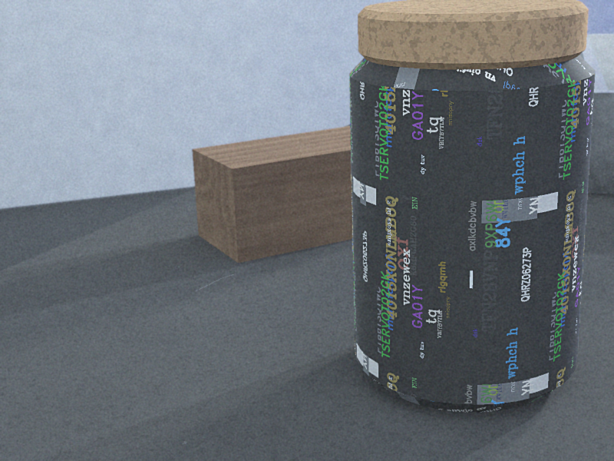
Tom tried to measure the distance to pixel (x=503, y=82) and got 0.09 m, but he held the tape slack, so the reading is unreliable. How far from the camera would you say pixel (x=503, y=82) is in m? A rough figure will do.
0.25 m.

